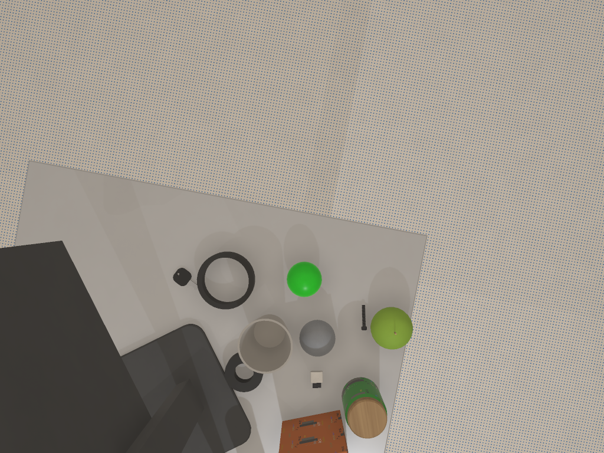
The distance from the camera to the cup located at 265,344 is 35 inches.
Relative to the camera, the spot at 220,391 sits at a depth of 35 inches.
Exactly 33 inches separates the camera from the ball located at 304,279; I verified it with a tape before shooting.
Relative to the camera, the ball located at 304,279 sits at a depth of 33 inches.
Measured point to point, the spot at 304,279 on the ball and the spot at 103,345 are 12 inches apart.
